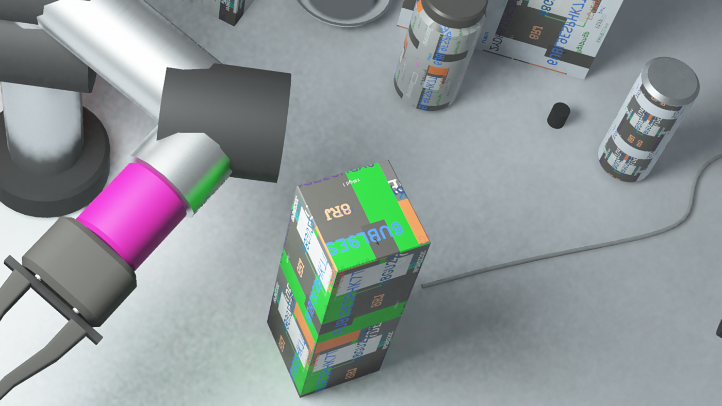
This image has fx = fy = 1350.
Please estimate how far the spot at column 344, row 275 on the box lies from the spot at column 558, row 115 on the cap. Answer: 42 cm
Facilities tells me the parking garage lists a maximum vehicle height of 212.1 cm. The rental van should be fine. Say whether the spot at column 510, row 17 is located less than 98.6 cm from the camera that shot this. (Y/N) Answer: N
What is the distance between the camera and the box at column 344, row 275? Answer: 93.7 cm
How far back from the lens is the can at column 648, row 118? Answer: 119 cm
